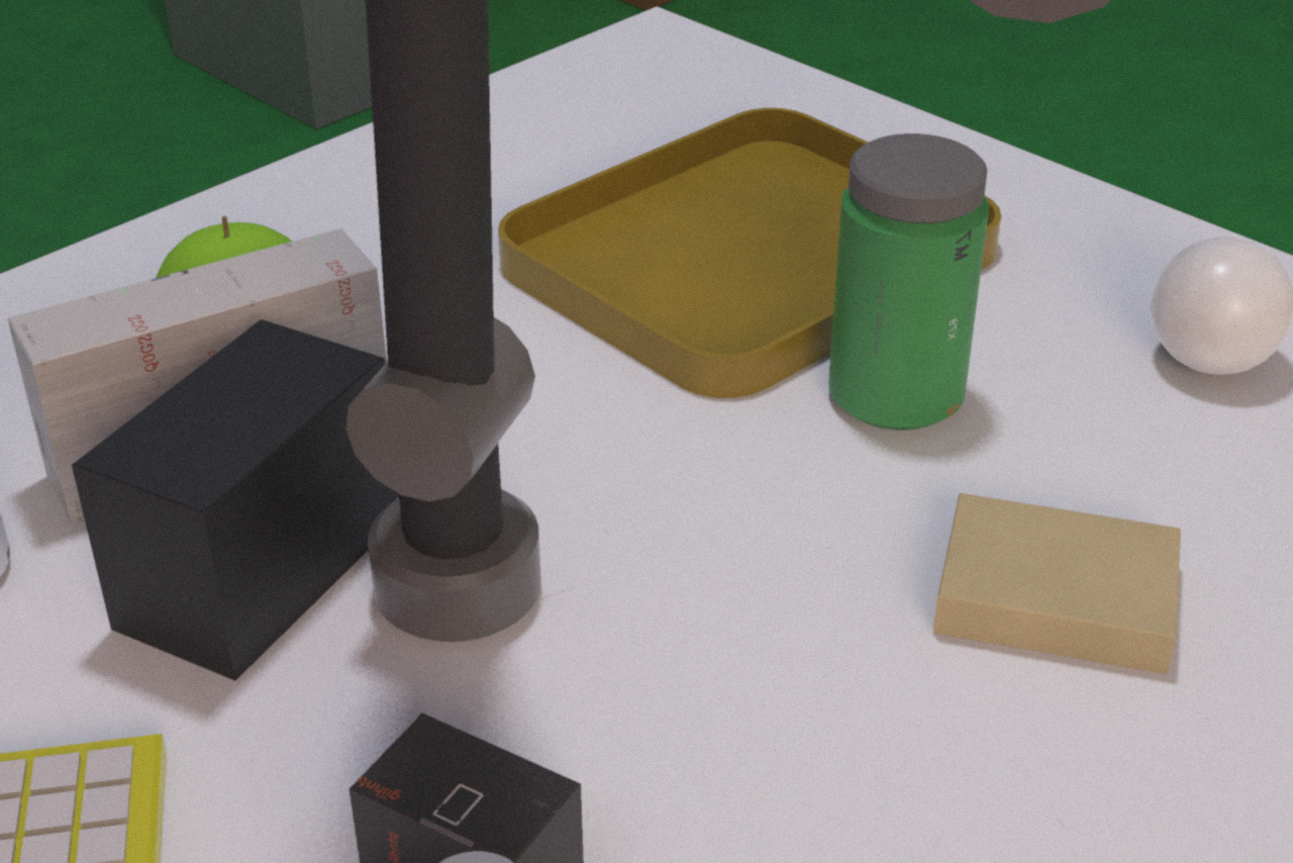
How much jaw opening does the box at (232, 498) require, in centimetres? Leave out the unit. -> 10.7
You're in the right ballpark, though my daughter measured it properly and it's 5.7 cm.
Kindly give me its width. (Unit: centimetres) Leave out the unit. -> 5.7
